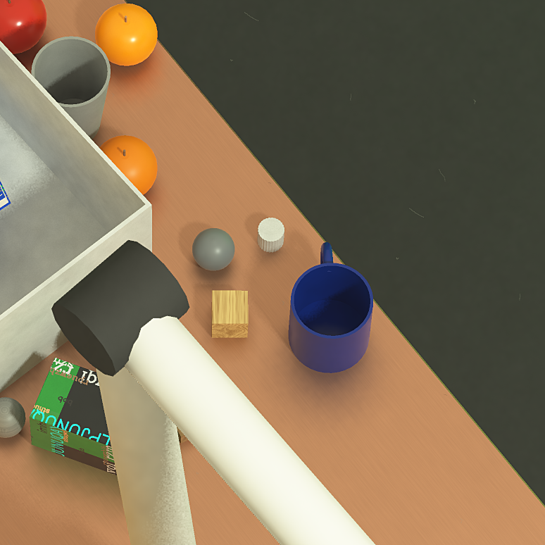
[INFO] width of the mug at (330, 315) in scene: 0.08 metres
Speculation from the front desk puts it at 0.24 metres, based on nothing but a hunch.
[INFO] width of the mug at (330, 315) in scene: 0.08 metres
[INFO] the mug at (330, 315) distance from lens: 4.12 metres
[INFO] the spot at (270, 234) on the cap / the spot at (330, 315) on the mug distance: 0.1 metres
